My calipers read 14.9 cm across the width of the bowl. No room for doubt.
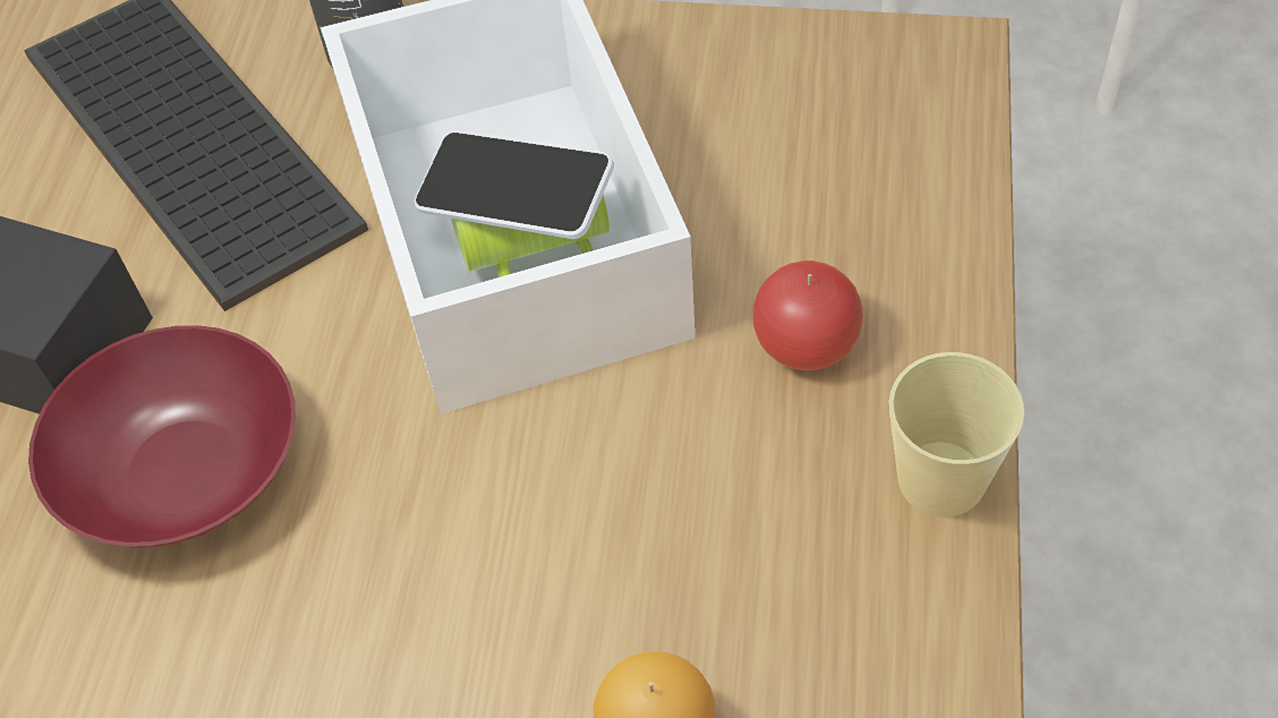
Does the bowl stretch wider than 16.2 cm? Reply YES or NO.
NO

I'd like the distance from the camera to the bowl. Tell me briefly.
The bowl has a depth from the camera of 91.7 cm.

